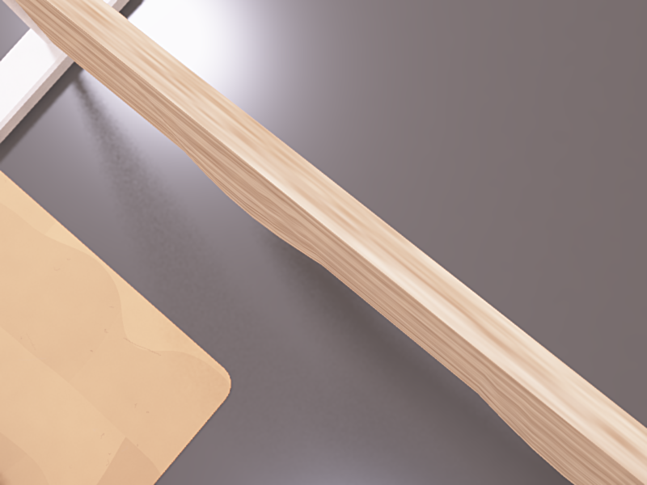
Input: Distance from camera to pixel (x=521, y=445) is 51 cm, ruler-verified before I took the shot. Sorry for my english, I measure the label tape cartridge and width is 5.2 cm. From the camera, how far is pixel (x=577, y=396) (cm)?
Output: 27.8 cm
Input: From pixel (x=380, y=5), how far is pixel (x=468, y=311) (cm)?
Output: 33.2 cm
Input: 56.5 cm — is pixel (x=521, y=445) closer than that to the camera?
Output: yes
